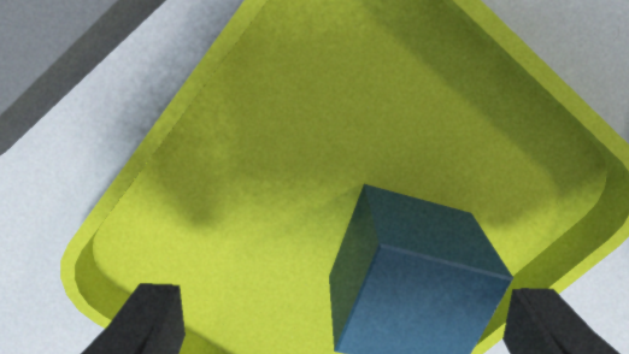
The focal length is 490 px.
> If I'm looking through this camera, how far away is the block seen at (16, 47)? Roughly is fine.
Estimated at 10 cm.
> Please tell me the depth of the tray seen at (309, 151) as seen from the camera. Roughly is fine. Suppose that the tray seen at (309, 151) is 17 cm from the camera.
It's 17 cm away.
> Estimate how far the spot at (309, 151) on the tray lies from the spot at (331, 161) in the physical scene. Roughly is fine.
Straight line: 1 cm.
